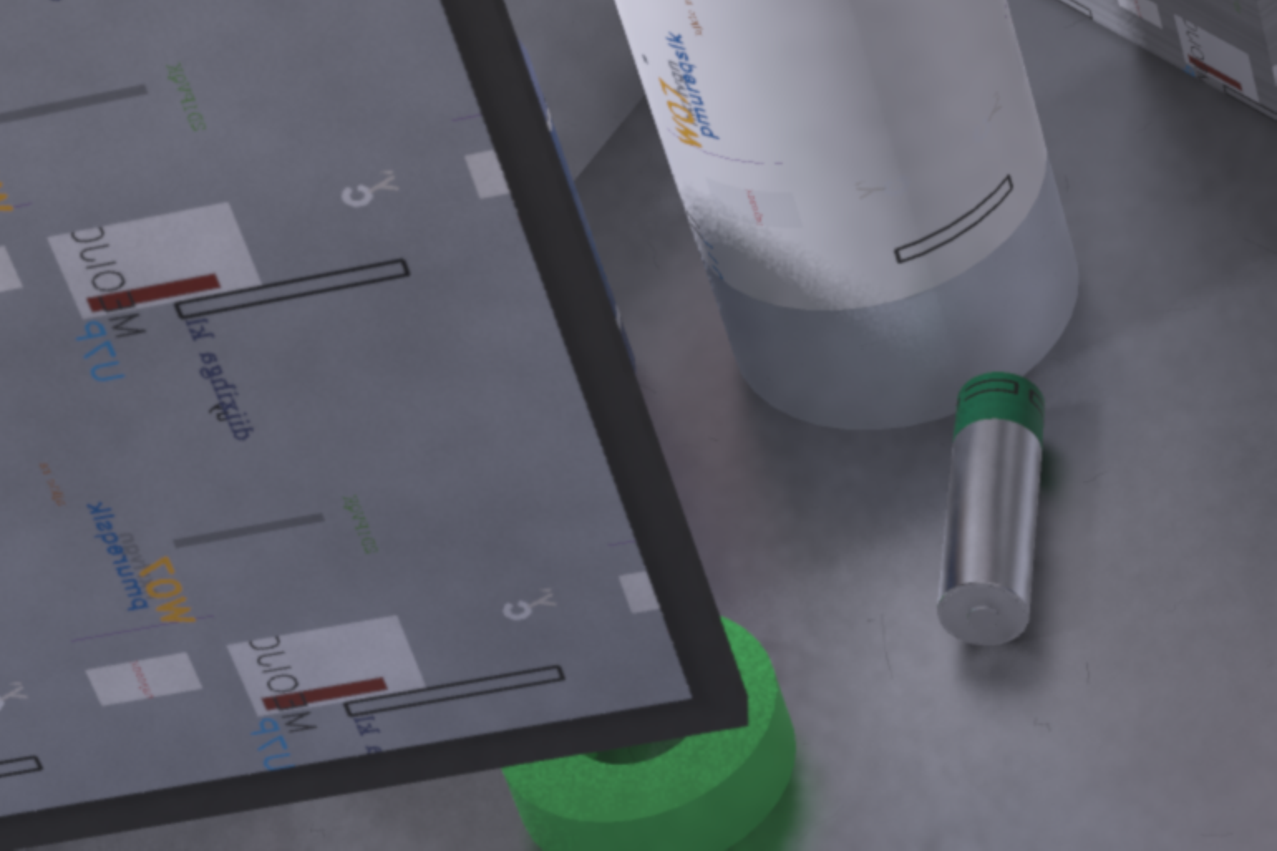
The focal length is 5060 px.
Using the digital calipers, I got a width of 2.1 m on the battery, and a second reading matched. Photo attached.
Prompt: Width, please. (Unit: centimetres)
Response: I think there's been a mix-up: it looks like 2.1 centimetres, not 2.1 m.

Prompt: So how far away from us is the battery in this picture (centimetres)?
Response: 116.4 centimetres.

